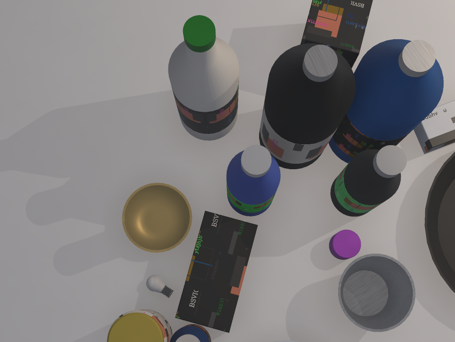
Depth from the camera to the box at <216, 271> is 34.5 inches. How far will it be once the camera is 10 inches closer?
24.5 inches.

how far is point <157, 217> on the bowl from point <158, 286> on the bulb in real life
3.5 inches.

